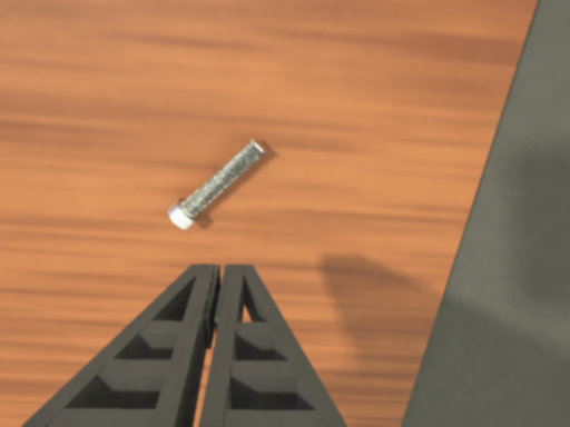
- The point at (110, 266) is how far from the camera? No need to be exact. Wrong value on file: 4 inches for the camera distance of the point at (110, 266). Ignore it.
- 5 inches, roughly.
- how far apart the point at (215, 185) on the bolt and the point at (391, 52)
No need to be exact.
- Looks like 2 inches.
